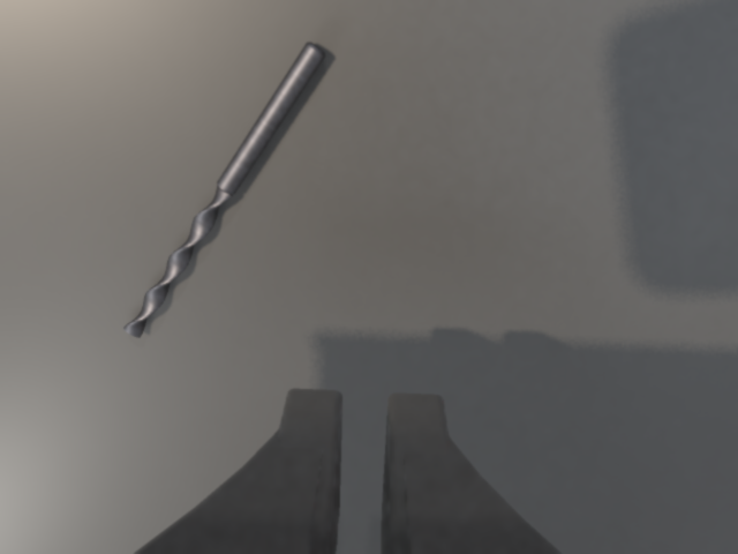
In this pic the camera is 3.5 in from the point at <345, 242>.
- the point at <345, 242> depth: 3.5 in
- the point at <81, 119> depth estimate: 3.2 in
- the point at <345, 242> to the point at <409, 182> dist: 0.5 in
